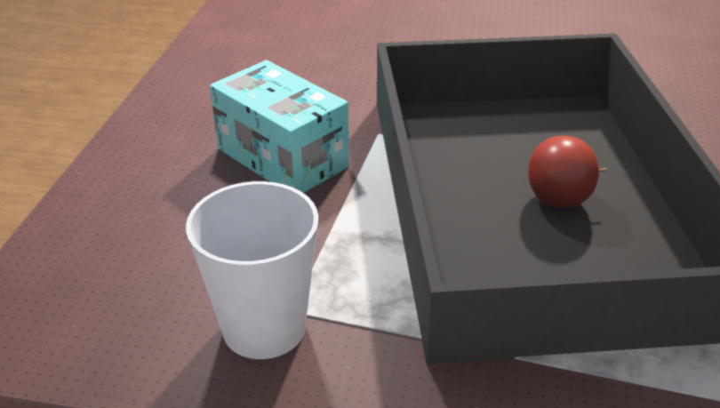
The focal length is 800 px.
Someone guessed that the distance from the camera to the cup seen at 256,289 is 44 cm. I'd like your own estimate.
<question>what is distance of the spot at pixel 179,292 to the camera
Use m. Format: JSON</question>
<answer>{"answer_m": 0.663}</answer>
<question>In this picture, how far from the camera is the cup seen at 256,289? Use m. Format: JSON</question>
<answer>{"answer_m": 0.545}</answer>
